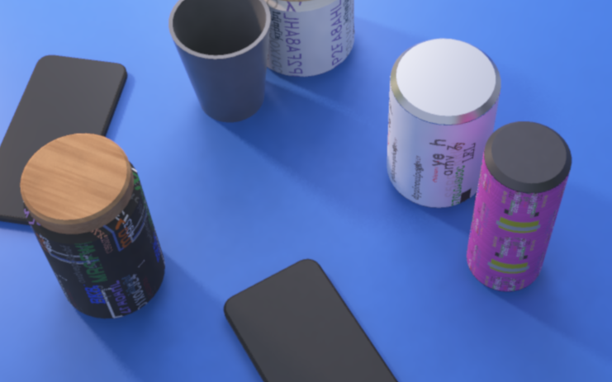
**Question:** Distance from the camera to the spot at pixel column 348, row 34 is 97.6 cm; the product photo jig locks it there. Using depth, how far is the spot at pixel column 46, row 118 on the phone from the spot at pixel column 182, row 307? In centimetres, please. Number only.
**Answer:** 23.4

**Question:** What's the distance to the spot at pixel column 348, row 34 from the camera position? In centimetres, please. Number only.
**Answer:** 97.6

